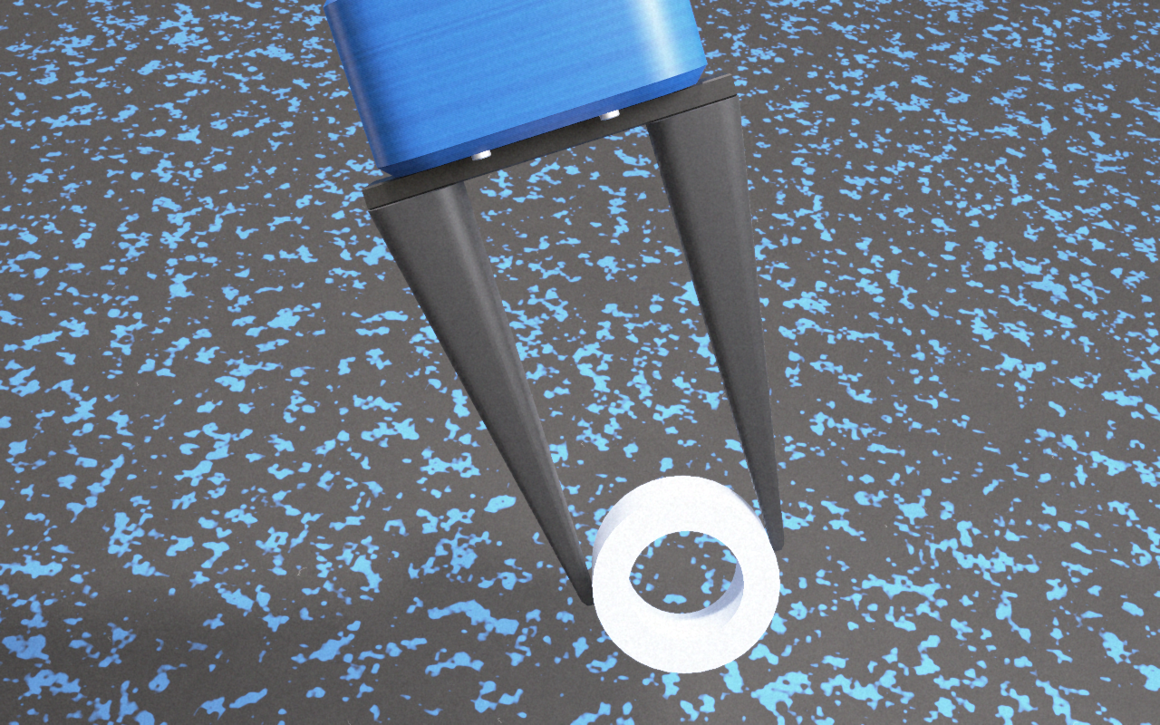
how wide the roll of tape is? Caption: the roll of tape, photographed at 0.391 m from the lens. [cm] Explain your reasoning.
Distance from the camera = 39.1 cm (from the question)
Endpoints: (592, 580), (778, 568)
Size in the image = sqrt((778 - 592)^2 + (580 - 568)^2) = 186 px
Focal length ≈ 1420 px
Physical size = distance from the camera * size in the image / focal length = 39.1 * 186 / 1420 = 5.1 cm
